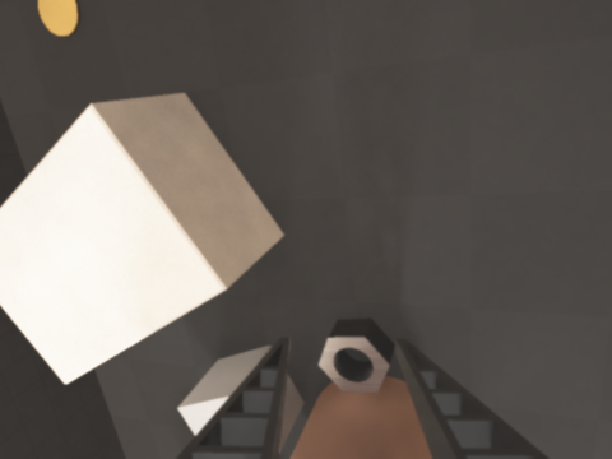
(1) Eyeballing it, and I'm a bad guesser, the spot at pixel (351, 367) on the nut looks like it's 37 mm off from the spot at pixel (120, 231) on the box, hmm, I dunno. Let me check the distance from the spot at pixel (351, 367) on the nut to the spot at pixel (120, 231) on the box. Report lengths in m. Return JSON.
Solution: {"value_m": 0.105}
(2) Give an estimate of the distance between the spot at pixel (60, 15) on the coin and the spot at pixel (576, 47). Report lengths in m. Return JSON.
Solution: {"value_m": 0.185}
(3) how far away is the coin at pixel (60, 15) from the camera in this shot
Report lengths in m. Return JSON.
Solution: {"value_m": 0.172}
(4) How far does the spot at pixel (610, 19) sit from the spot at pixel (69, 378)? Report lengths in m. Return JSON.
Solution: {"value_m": 0.224}
